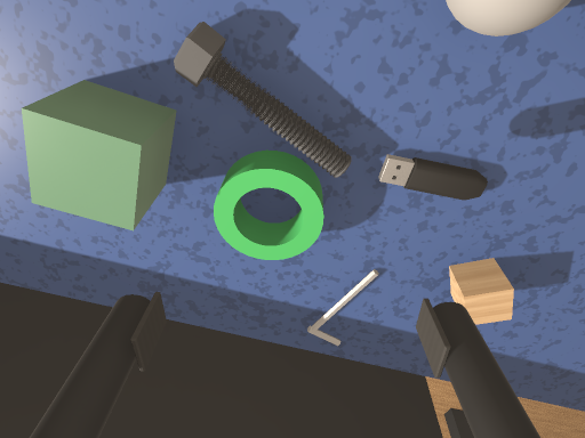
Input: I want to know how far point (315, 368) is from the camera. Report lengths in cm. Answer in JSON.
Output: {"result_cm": 64.3}
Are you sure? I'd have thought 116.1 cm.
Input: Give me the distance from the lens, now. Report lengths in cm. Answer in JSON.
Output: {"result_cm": 64.3}
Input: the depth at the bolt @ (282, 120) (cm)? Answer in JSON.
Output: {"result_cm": 14}
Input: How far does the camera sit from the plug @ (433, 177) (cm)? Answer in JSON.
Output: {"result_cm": 15.7}
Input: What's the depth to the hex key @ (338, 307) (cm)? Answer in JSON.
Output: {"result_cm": 21.4}
